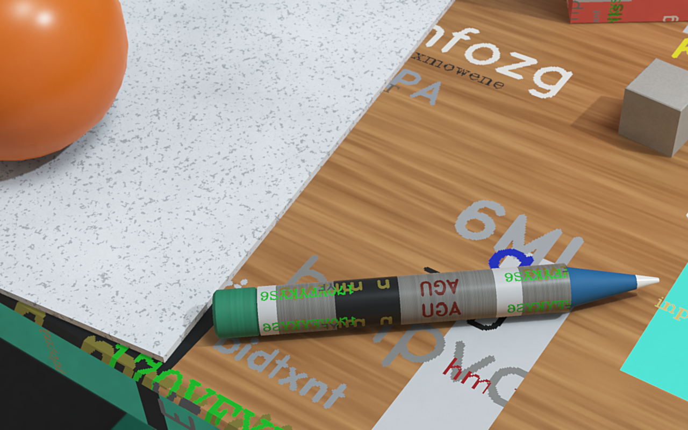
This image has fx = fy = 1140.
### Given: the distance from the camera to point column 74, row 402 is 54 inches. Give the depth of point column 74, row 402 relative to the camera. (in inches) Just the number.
54

